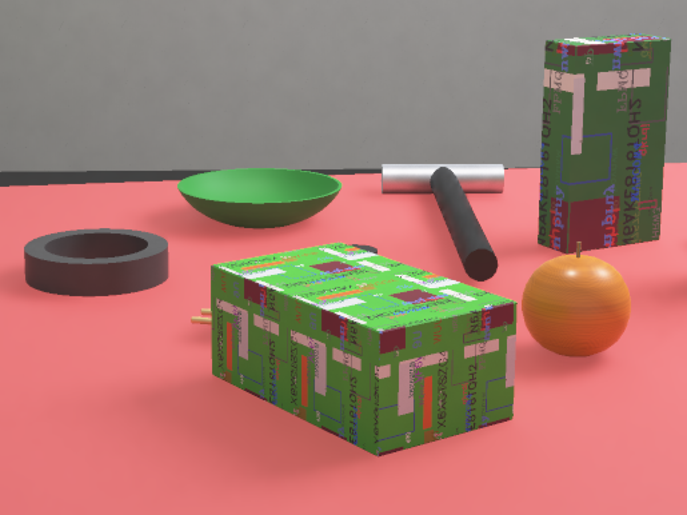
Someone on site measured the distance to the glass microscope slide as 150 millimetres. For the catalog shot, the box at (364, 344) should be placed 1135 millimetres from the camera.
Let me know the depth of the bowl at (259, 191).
1415 millimetres
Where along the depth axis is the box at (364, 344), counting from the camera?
843 millimetres
